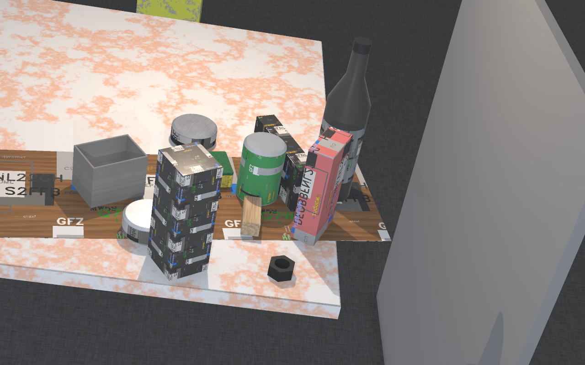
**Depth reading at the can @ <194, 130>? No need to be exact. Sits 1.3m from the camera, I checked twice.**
I'll go with the given 1.3m.

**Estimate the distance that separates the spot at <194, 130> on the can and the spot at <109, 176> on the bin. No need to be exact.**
I get 0.2m.

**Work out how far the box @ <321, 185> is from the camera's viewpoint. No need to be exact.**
That's 1.1m.

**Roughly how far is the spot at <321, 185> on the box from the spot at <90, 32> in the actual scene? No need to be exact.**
I get 0.6m.

